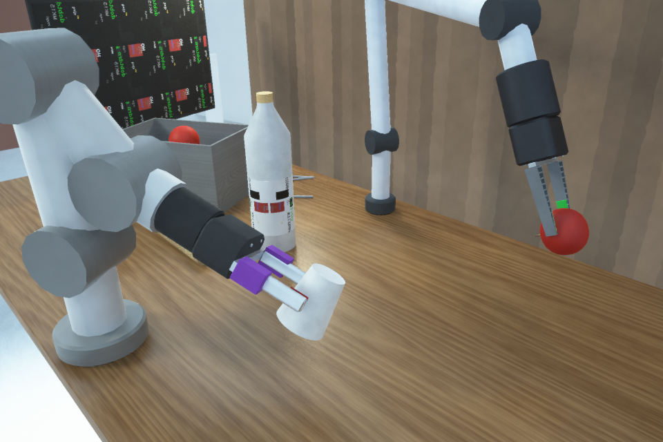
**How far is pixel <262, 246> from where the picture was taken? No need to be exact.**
Its depth is about 41 in.

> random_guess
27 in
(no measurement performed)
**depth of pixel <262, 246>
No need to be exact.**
I'd estimate 41 in.

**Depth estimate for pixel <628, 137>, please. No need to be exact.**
Depth: 42 in.

